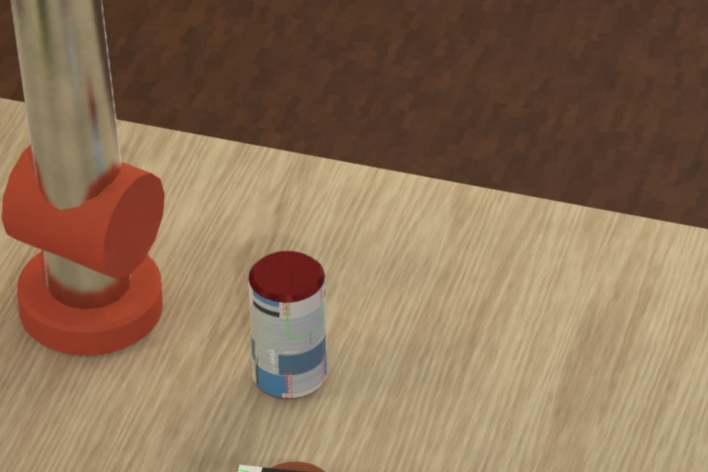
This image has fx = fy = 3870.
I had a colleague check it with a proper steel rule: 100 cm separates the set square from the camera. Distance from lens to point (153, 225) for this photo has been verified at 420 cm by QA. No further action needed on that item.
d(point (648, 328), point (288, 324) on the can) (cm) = 42
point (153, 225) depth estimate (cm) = 420
